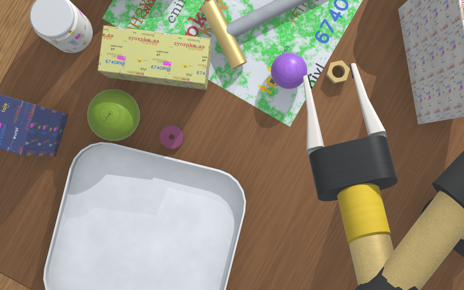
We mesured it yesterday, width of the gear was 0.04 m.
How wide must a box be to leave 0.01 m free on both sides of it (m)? 0.06
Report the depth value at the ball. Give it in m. 1.34
